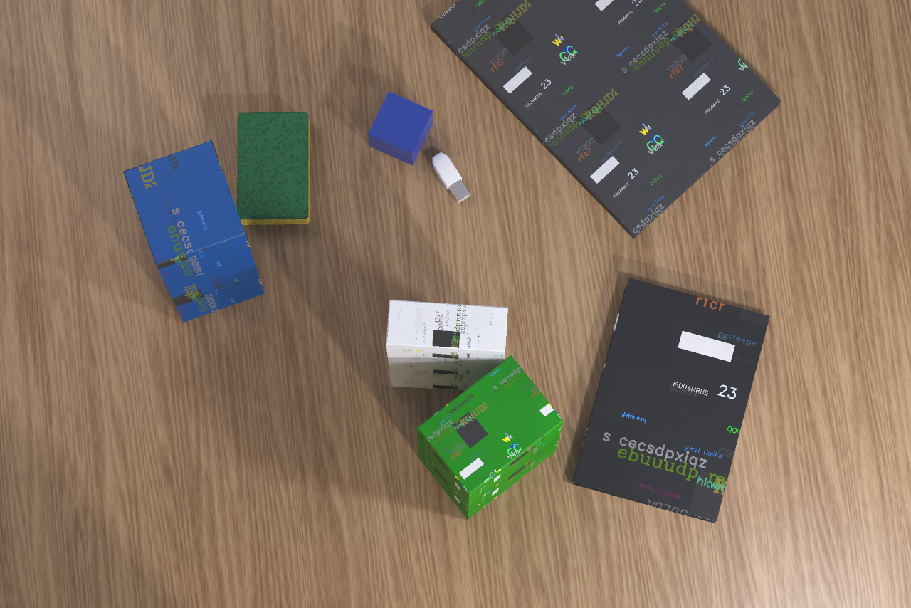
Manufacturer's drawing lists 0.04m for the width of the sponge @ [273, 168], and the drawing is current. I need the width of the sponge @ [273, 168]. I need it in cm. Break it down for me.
True size = 4.0 cm (given)
There's nothing to calculate: the width is 4.0 cm.
